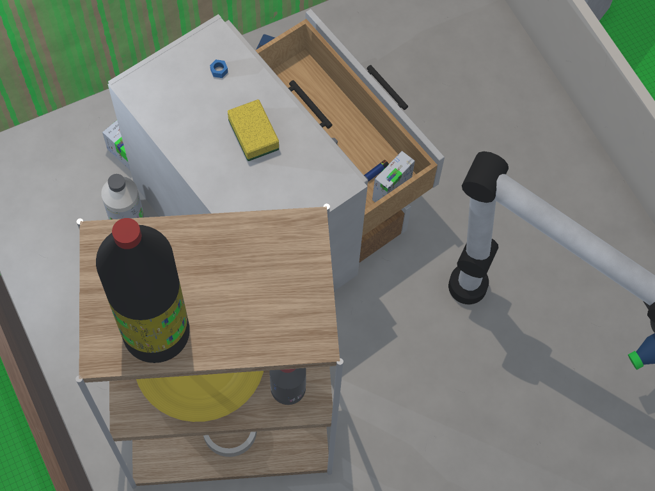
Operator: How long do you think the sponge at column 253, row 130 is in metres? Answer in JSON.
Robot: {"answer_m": 0.09}
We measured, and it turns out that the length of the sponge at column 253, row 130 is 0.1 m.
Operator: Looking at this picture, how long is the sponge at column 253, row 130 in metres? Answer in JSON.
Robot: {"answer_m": 0.1}
